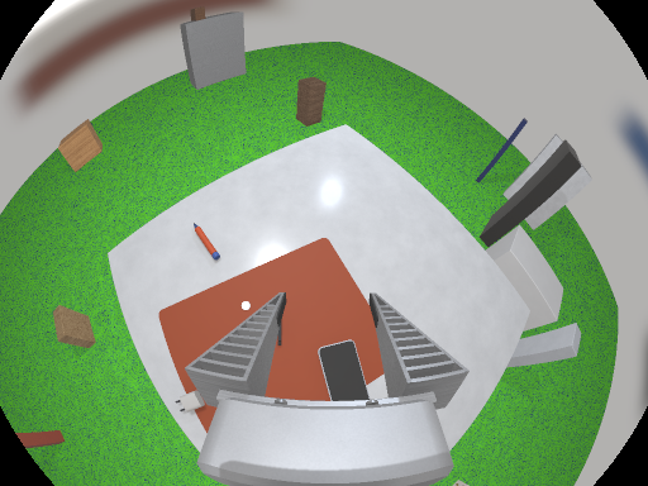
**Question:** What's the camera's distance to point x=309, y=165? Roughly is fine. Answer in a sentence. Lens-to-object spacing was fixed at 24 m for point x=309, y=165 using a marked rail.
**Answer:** Roughly 24 inches. The 24 m figure must have the wrong number or unit.

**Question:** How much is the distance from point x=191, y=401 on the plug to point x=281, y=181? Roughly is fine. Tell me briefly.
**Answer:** Looks like 22 inches.

